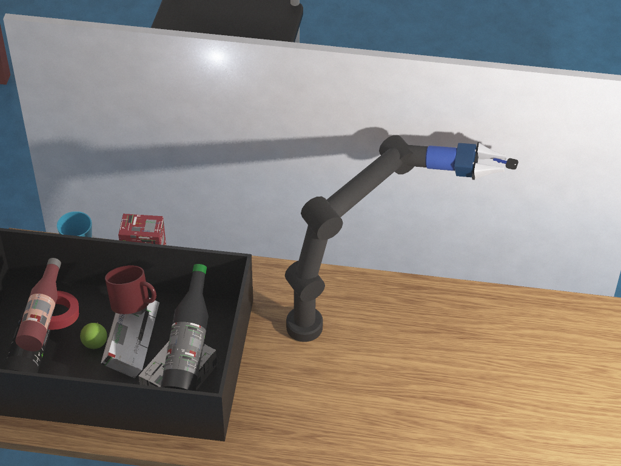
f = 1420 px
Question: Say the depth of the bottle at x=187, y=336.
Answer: 3.11m

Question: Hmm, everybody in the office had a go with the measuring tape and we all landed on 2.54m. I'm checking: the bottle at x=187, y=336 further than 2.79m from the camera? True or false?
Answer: false

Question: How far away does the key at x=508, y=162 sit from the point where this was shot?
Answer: 2.7m

